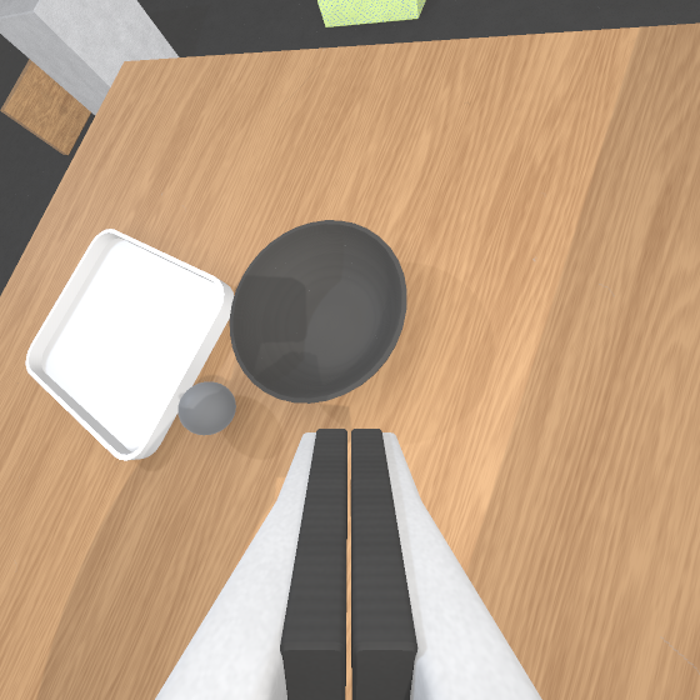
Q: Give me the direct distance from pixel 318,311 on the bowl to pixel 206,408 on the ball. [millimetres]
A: 106 millimeters.
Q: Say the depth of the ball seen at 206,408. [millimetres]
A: 217 millimeters.
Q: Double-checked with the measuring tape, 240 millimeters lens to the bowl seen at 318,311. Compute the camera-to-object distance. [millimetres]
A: 240 millimeters.
